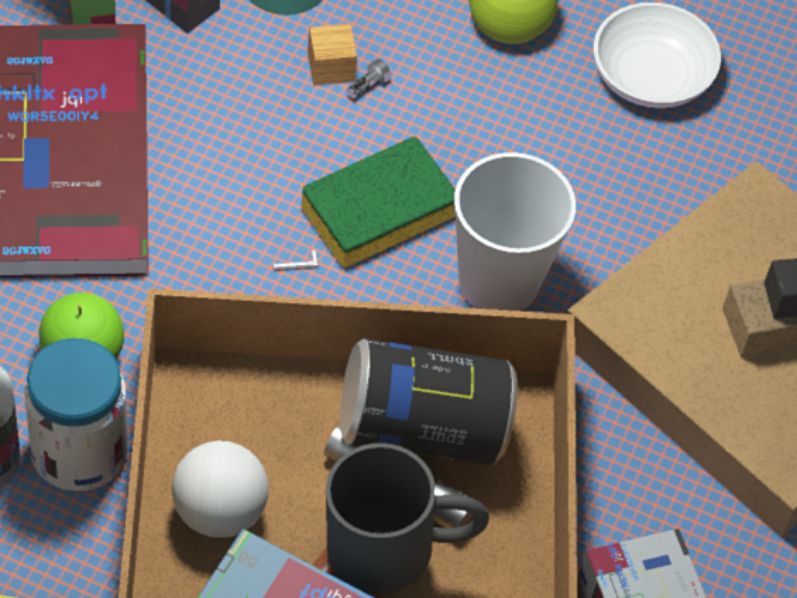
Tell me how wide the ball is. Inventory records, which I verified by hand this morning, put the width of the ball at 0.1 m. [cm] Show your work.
Actual size ≈ 10.0 cm (as stated)
Answer: 10.0 cm
